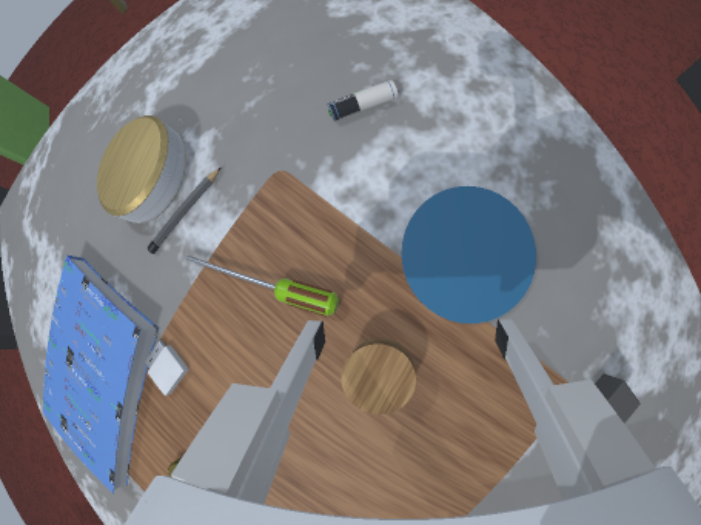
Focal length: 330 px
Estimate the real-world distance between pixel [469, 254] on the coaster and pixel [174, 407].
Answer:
Approximately 250 millimeters.
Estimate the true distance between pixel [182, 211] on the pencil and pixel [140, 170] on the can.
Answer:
Around 47 millimeters.
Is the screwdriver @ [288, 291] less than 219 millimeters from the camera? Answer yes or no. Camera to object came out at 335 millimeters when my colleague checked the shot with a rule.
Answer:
No
